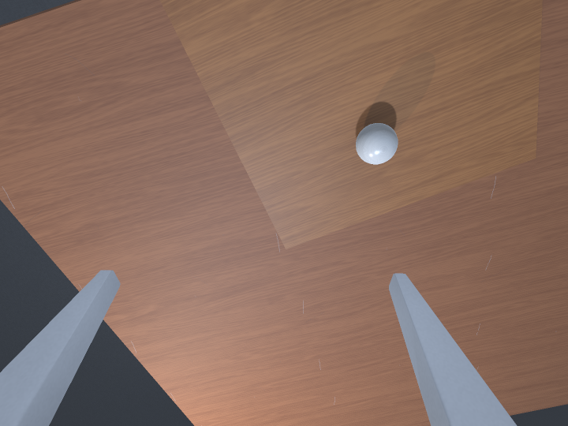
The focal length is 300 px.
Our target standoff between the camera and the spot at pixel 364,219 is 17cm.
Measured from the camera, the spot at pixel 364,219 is 43.2cm away.
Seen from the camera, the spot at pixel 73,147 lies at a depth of 35.4cm.
